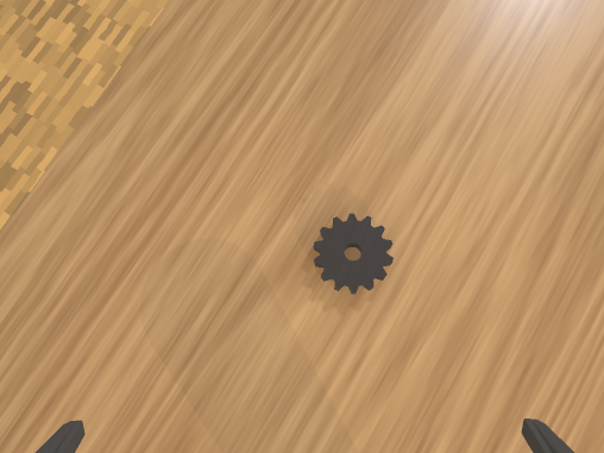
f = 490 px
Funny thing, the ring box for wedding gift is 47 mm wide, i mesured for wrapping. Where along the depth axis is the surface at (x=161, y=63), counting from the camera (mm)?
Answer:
330
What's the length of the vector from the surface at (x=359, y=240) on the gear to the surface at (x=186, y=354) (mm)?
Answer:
121
